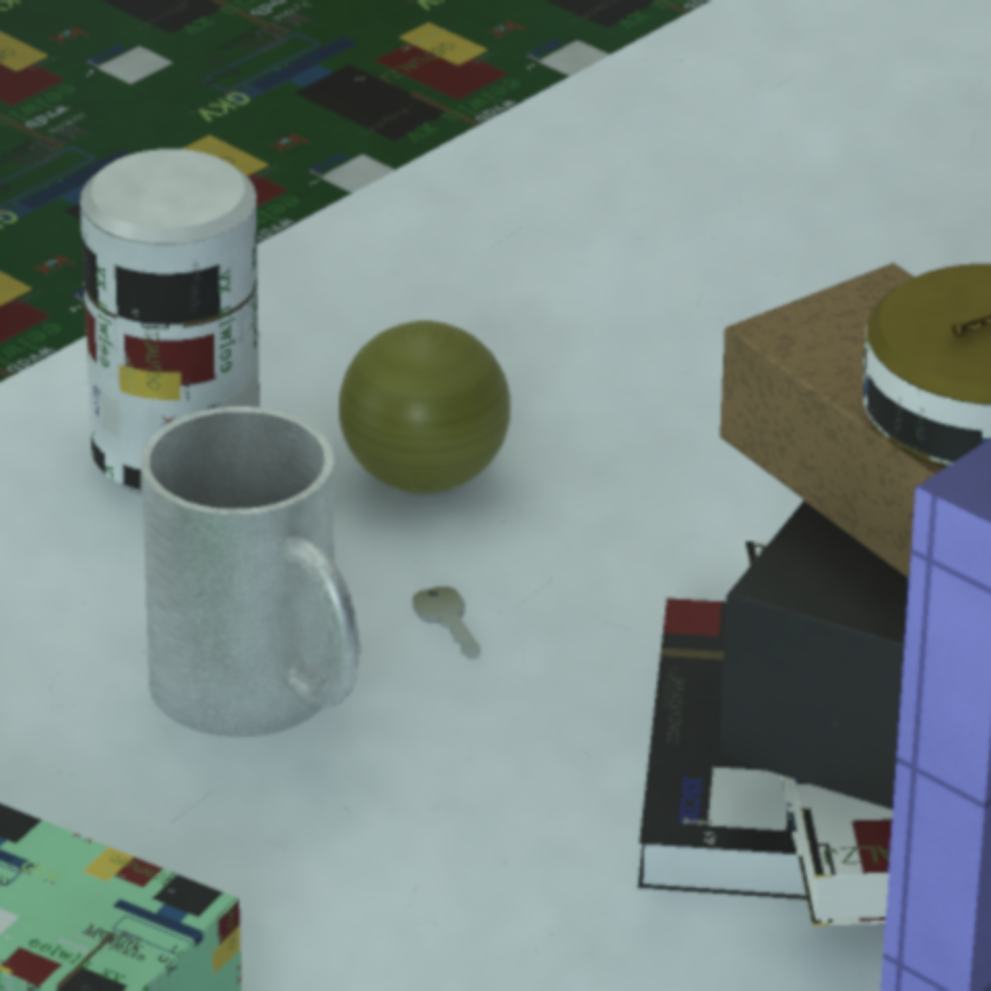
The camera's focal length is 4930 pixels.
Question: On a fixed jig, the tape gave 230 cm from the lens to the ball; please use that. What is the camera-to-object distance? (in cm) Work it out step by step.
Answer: Depth = 230.0 cm (as stated)
So the depth is 230.0 cm.
